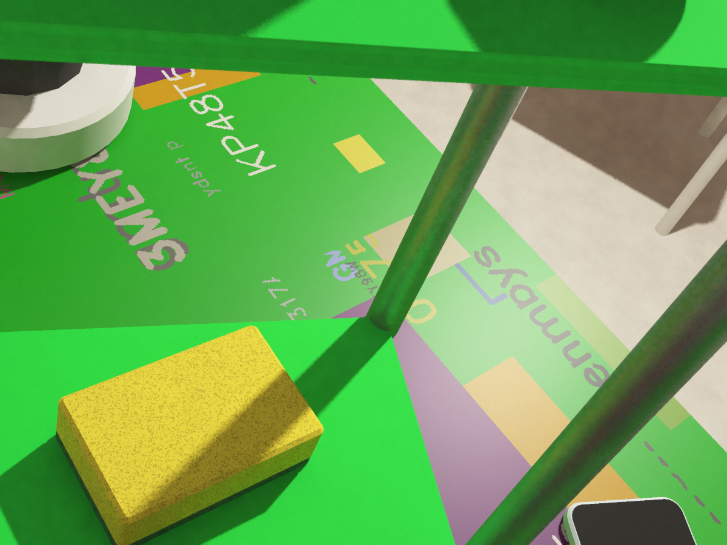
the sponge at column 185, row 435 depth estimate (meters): 0.45
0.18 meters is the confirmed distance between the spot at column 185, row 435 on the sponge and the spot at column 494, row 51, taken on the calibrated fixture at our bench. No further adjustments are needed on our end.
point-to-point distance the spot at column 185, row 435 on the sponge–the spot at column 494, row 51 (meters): 0.18
